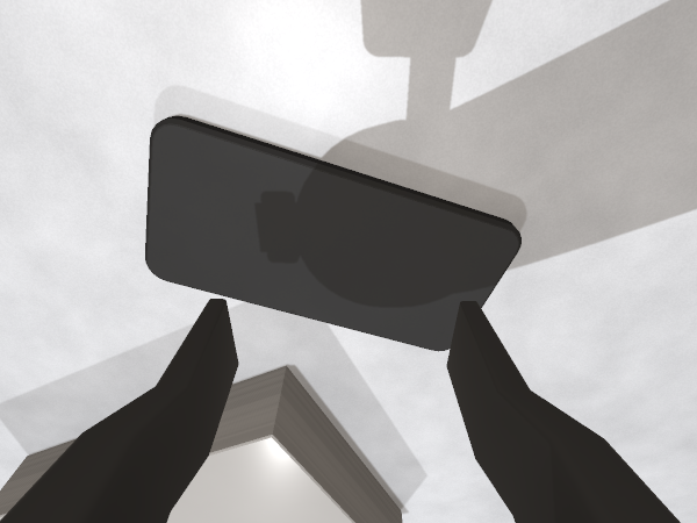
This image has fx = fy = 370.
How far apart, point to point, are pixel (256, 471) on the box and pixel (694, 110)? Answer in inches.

9.1

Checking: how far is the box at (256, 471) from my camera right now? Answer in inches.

7

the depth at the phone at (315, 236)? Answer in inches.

6

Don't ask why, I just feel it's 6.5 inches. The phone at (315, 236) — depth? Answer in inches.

6

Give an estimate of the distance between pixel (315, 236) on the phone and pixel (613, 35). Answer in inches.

4.7

